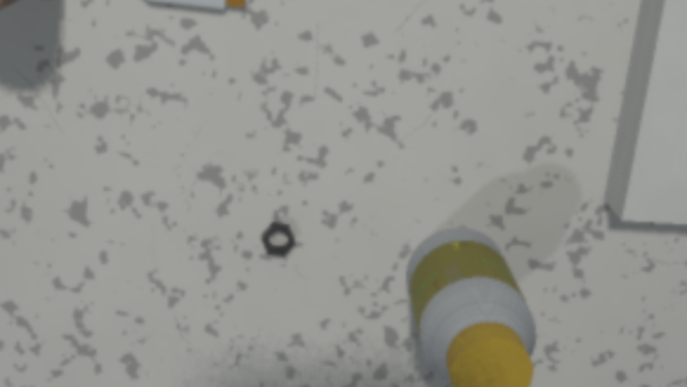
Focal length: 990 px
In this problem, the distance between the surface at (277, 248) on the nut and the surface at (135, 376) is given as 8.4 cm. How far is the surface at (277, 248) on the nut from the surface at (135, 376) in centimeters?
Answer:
8.4 cm
